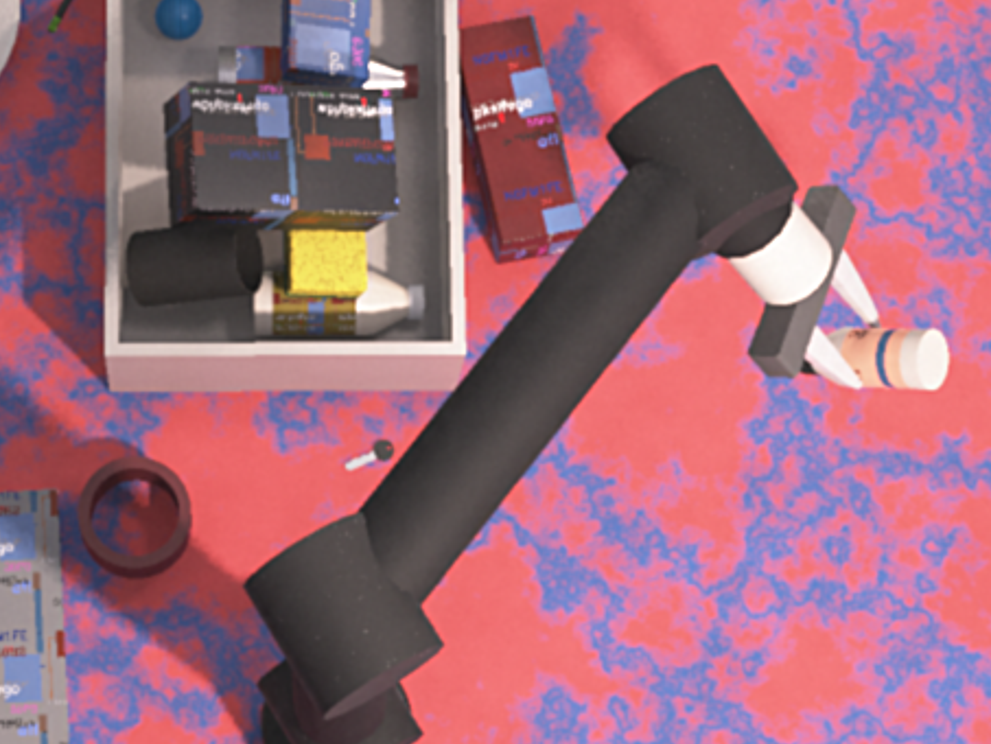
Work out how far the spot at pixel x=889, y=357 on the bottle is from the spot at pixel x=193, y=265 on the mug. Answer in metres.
0.61 metres
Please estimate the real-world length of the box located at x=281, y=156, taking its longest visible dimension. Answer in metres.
0.19 metres
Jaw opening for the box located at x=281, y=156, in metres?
0.12 metres
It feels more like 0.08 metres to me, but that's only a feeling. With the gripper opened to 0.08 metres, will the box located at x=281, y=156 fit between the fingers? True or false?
false
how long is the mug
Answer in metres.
0.12 metres
